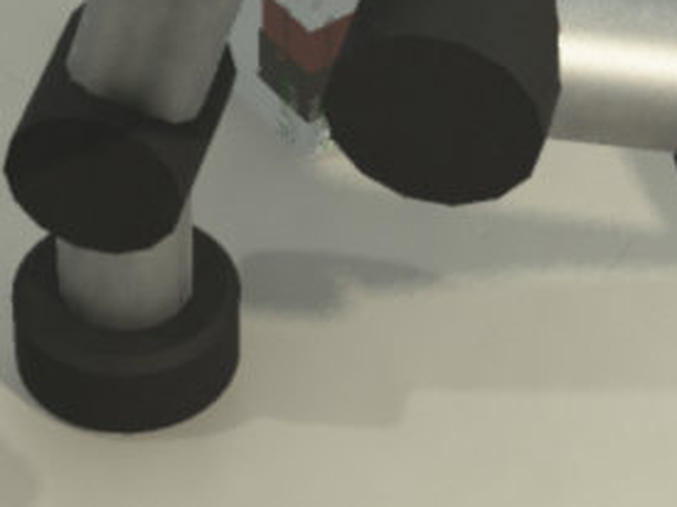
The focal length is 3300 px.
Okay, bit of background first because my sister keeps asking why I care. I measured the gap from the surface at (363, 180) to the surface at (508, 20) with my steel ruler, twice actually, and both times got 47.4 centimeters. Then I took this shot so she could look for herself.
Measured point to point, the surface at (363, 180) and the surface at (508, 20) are 47.4 centimeters apart.
